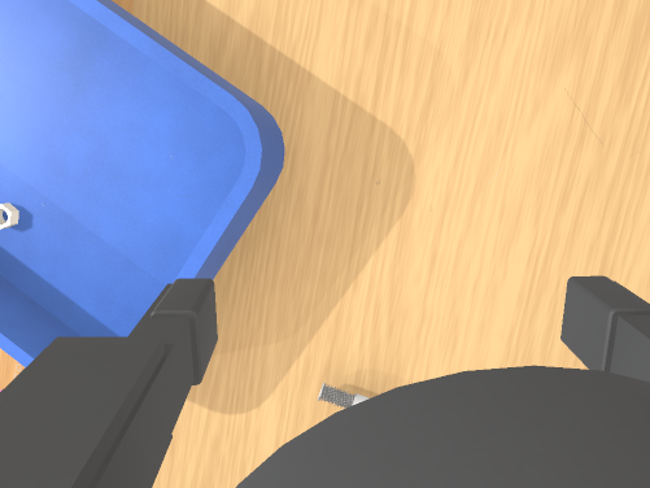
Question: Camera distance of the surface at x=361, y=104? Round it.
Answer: 21cm

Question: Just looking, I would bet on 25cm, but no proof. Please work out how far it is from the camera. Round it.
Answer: 21cm

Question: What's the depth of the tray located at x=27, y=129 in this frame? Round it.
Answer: 23cm

